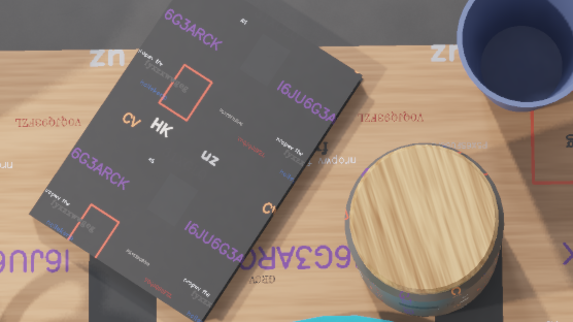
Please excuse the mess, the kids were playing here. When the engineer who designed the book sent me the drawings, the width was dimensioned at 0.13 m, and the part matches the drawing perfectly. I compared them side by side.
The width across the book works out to 0.13 m.
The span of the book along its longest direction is 0.19 m.
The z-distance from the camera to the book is 1.48 m.
